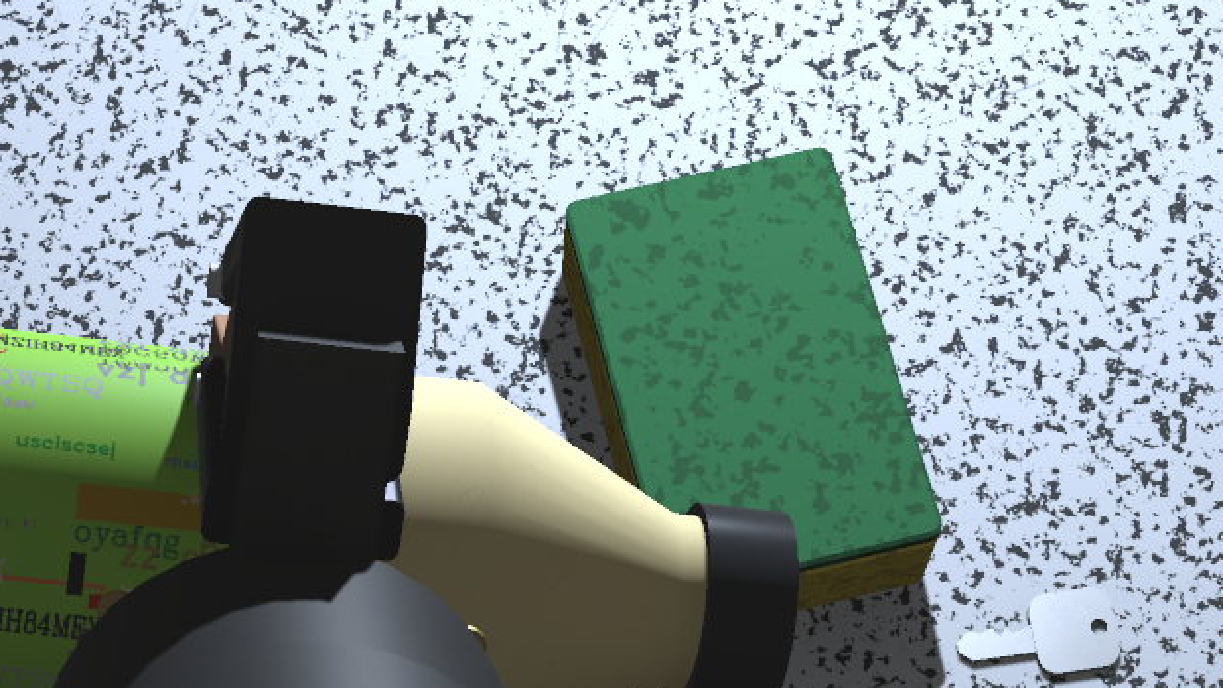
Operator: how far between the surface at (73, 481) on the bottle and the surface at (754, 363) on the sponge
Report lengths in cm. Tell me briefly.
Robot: Looks like 38.9 centimetres.
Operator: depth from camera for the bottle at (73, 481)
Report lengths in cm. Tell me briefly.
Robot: It's 49 centimetres away.
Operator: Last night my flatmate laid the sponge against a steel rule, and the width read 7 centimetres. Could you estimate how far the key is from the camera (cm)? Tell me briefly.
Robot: Depth: 87.2 centimetres.
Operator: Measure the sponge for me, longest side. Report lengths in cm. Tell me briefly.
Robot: 10.8 centimetres end to end.
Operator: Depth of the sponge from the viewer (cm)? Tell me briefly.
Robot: It's 85.7 centimetres away.
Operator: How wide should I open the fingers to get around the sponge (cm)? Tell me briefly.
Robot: 7 centimetres wide.
